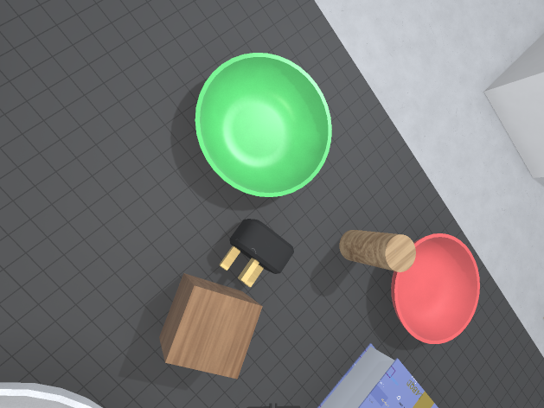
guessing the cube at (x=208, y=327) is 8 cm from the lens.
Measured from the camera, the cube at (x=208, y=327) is 23 cm away.
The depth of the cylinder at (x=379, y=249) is 27 cm.
